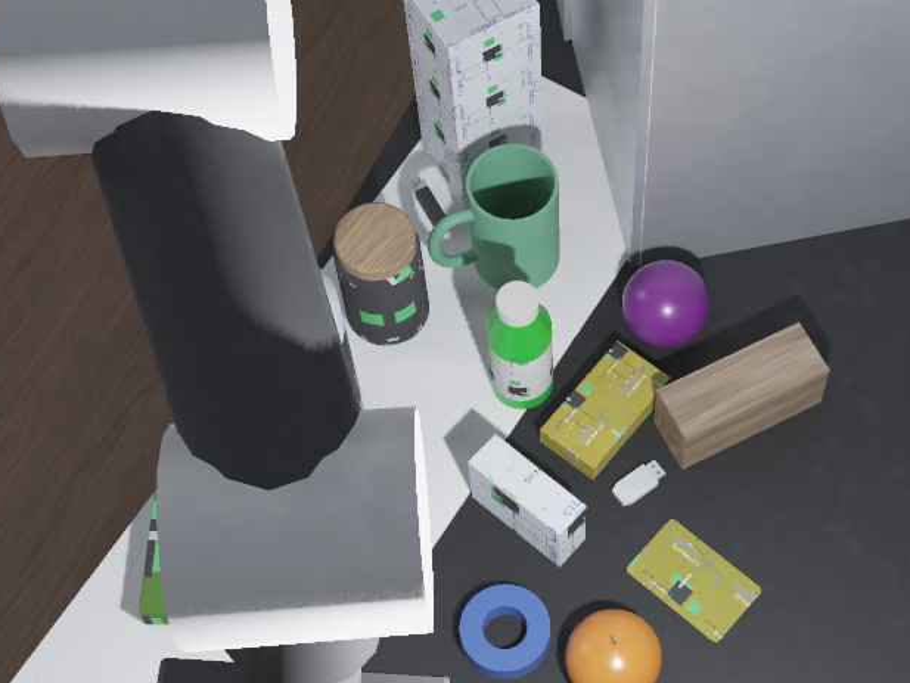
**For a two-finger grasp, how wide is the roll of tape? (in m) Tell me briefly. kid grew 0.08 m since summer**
Close to 0.06 m.

